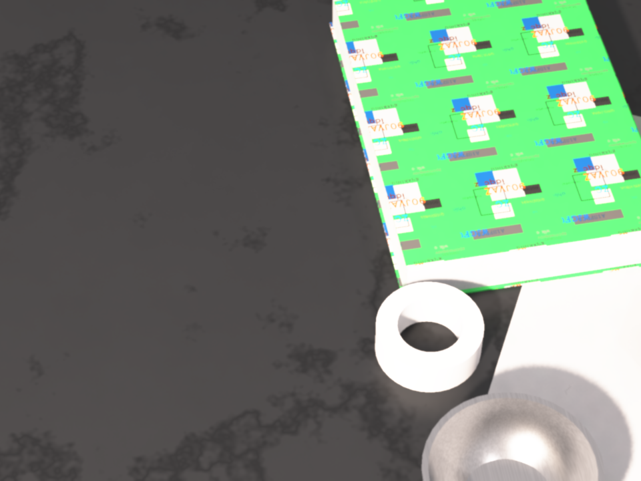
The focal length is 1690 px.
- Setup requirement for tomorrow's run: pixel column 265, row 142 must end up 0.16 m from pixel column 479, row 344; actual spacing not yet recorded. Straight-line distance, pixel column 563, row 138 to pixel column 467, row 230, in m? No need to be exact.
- Approximately 0.08 m
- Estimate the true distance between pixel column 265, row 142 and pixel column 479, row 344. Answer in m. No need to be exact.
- Approximately 0.18 m
